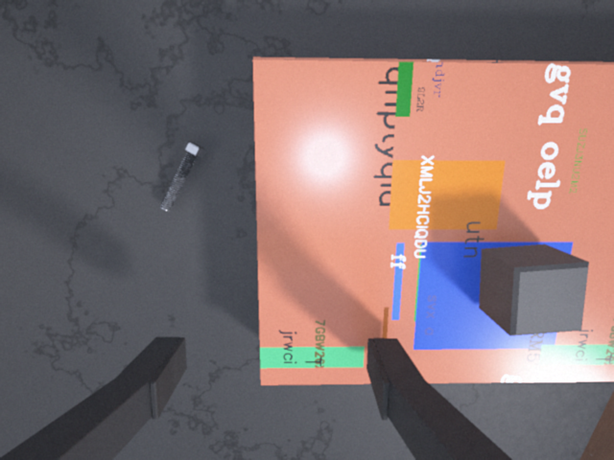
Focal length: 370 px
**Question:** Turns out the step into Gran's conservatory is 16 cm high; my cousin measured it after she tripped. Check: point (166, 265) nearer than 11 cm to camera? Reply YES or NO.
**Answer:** NO

